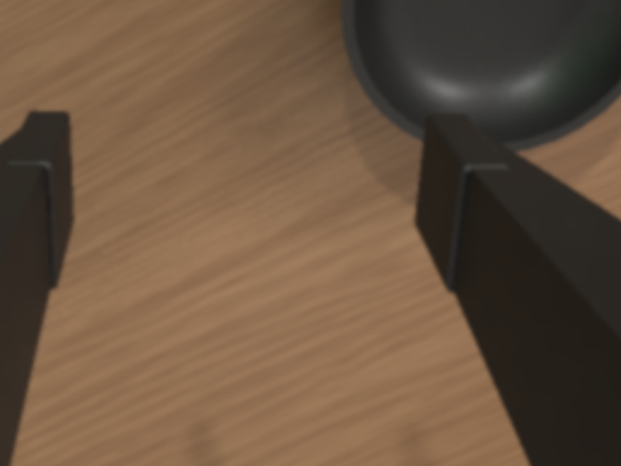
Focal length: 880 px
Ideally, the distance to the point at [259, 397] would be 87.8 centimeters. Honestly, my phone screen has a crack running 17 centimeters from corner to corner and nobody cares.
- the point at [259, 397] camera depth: 29 centimeters.
